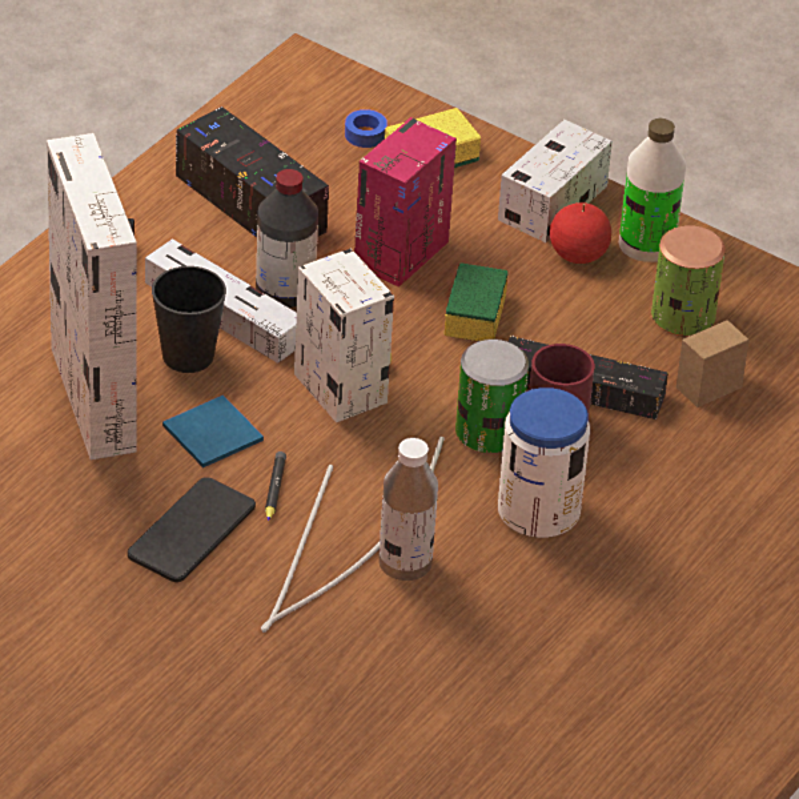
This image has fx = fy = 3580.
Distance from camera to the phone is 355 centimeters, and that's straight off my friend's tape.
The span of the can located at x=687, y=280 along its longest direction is 11 centimeters.
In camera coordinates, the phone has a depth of 355 centimeters.
